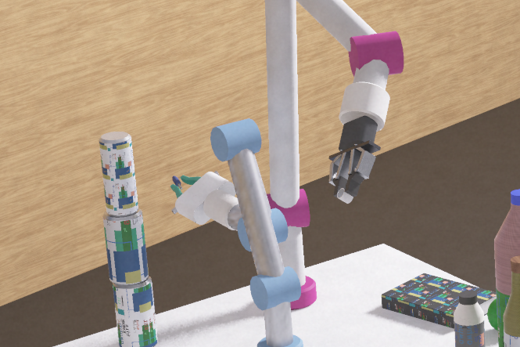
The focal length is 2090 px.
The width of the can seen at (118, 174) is 5cm.
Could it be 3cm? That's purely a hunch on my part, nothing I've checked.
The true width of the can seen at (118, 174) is 5cm.
